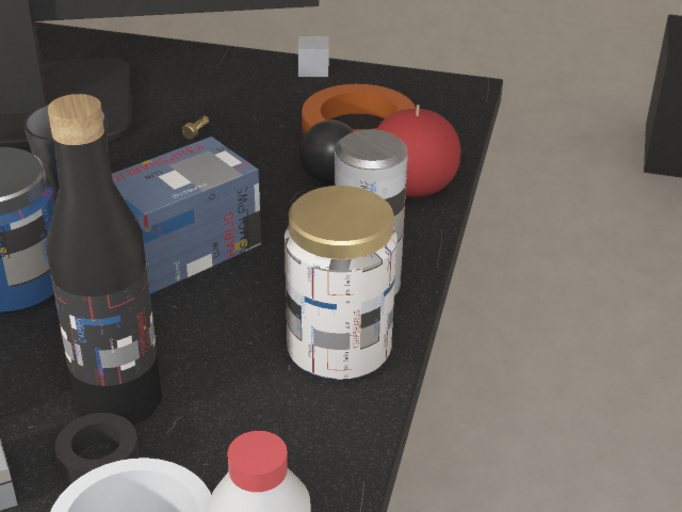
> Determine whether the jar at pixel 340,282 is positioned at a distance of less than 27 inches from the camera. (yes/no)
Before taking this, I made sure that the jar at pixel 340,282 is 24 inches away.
Yes
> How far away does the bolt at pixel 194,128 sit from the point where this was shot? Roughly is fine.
The scene depth at the bolt at pixel 194,128 is 35 inches.
